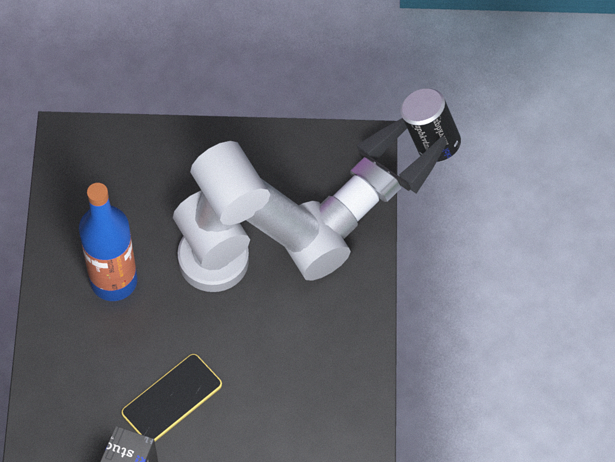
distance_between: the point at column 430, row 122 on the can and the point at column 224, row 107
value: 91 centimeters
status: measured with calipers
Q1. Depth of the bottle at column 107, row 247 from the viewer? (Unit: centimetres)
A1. 249 centimeters

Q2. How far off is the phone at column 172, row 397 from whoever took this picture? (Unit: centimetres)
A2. 257 centimeters

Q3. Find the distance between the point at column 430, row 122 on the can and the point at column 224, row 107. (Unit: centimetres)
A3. 91 centimeters

